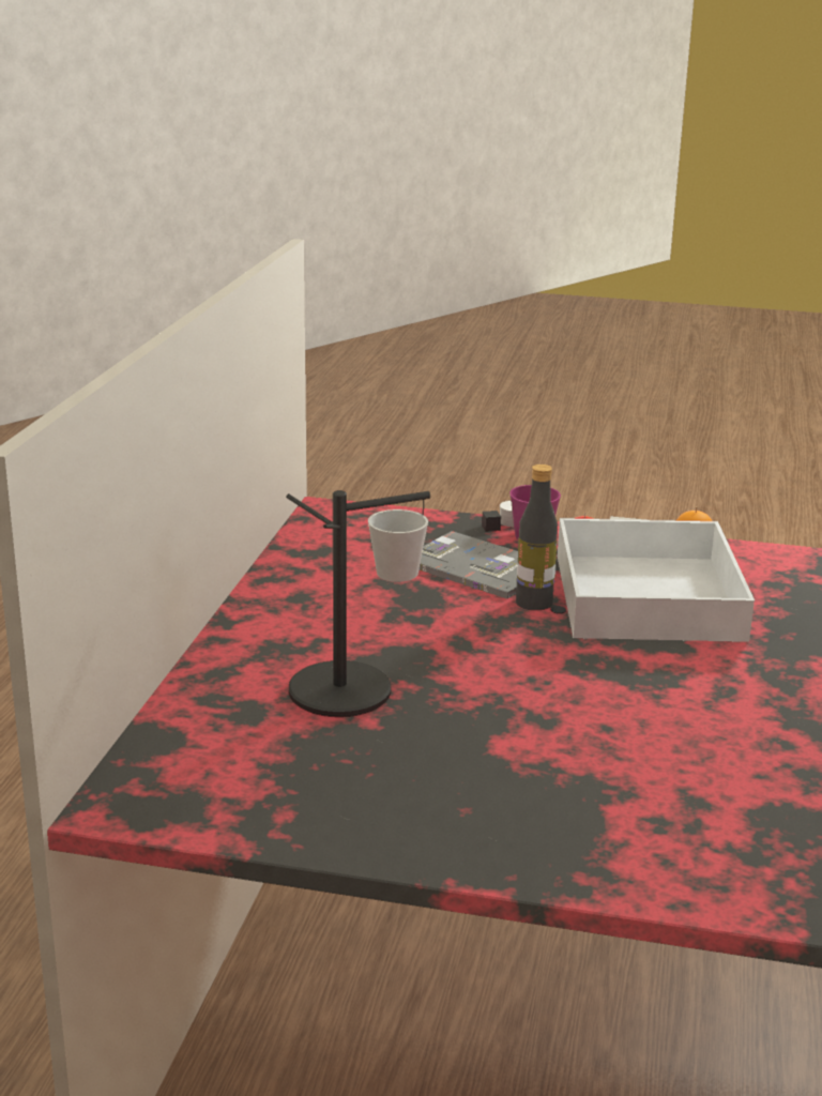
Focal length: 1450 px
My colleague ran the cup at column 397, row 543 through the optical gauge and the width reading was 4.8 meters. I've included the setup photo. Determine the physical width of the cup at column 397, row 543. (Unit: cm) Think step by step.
4.8 meters can't be right, so I'll go by the picture.
Depth ≈ 196.6 cm
Endpoints: (373, 545), (422, 545)
Apparent size = 422 - 373 = 49 px
True size = depth · apparent size / focal length = 196.6 · 49 / 1450 = 6.6 cm
